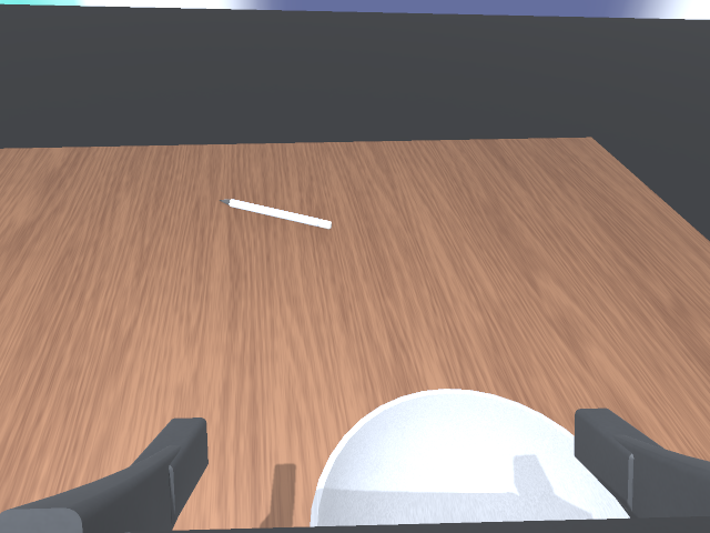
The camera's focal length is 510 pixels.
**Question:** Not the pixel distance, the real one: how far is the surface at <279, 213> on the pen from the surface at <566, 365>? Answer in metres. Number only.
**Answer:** 0.27

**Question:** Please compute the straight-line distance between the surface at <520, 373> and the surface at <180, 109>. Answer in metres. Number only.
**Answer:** 2.61

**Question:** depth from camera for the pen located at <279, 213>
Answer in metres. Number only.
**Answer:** 0.46

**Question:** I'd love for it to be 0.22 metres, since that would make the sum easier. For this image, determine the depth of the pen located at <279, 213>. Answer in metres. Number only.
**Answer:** 0.46

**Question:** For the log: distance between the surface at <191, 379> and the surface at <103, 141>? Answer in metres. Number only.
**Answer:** 2.3

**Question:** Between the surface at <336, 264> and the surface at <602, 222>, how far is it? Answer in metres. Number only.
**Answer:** 0.27

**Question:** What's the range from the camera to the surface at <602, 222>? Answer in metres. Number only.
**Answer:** 0.5

